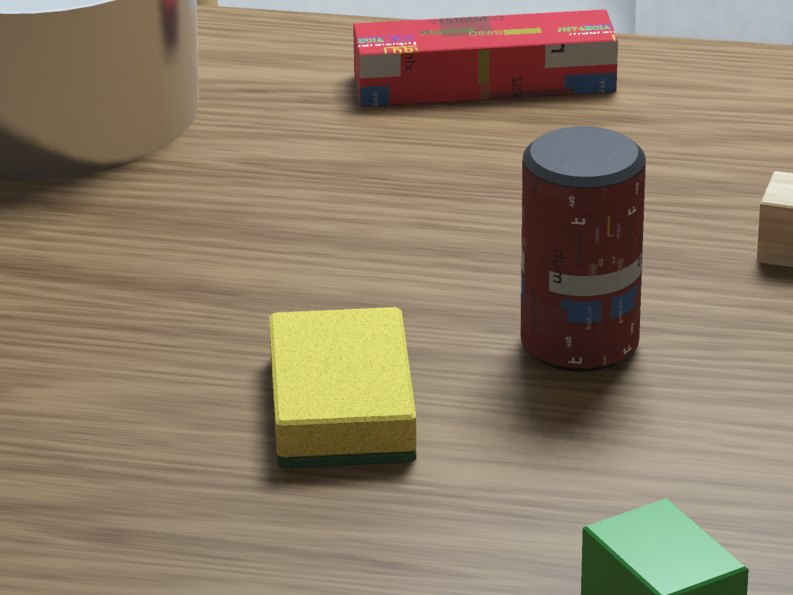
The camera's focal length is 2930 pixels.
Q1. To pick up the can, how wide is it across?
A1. 0.06m

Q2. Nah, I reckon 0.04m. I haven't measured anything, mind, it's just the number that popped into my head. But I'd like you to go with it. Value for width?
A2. 0.06m

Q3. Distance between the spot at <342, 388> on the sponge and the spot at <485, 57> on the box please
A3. 0.4m

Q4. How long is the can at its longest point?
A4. 0.13m

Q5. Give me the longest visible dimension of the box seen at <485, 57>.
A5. 0.17m

